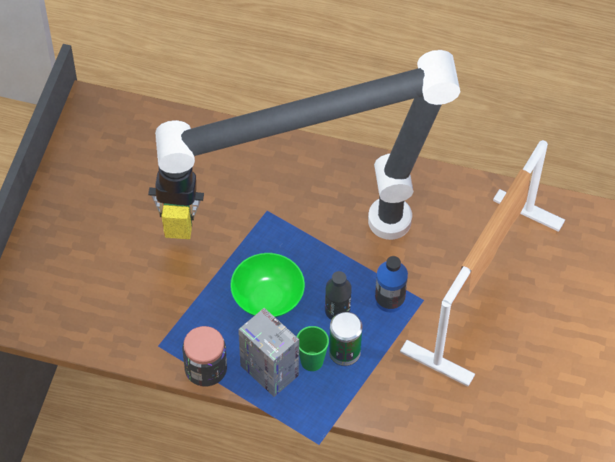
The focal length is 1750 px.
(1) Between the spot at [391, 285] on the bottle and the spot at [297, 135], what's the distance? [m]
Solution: Approximately 0.51 metres
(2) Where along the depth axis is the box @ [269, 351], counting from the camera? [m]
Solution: Approximately 3.48 metres
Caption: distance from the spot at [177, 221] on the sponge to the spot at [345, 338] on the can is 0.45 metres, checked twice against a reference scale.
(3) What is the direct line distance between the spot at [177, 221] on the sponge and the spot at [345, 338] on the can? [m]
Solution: 0.45 metres
